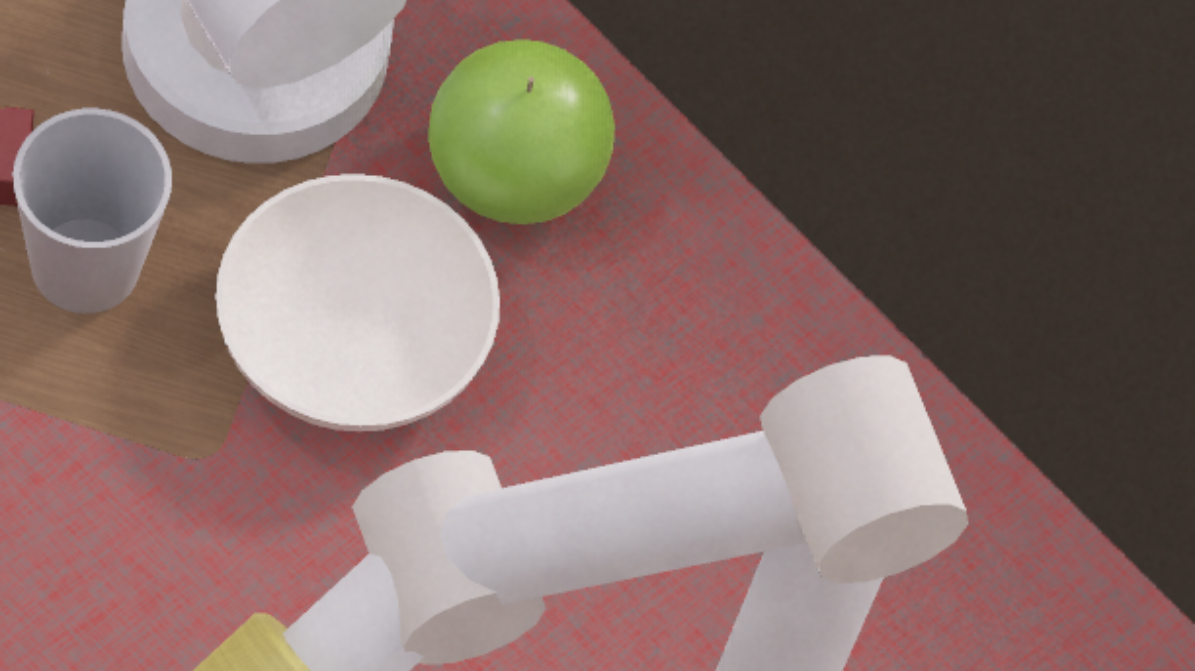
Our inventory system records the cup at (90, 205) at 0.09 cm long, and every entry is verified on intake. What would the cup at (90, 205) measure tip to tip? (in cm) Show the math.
0.09 cm can't be right, so I'll go by the picture.
Distance from the camera ~ 338.3 cm
Edge pixels: (92, 110), (92, 313)
Apparent size = 313 - 110 = 203 px
Focal length ~ 7560 px
Actual size = distance from the camera * apparent size / focal length = 338.3 * 203 / 7560 = 9.1 cm
